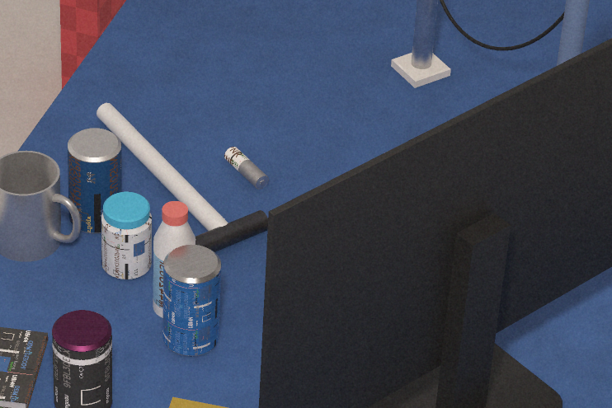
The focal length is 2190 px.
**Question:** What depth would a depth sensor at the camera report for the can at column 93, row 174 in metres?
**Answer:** 2.67 meters

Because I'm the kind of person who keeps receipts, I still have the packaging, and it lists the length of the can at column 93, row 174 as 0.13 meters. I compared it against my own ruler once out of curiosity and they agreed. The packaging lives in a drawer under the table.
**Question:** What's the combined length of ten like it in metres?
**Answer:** 1.3 meters

